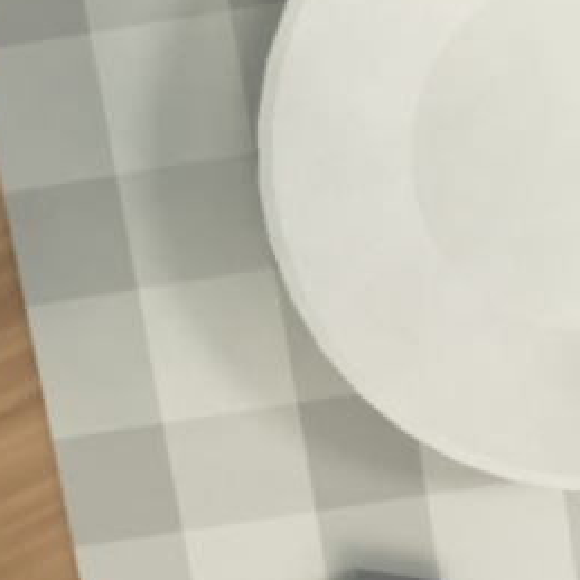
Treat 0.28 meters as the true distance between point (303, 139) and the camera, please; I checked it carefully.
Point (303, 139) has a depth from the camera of 0.28 meters.
